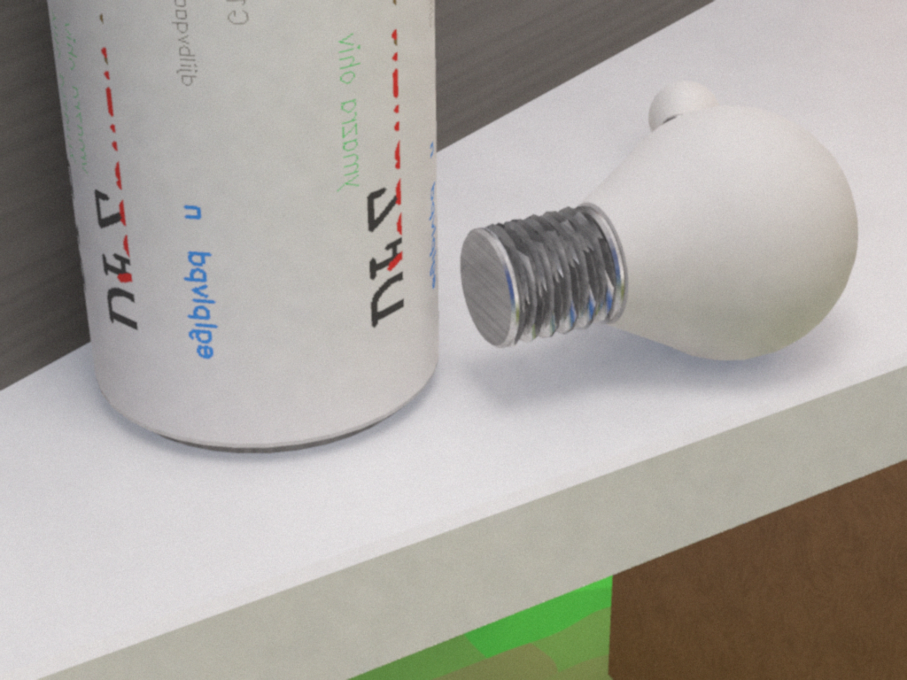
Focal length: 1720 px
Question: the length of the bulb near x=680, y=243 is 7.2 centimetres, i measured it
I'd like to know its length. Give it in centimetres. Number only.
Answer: 7.2

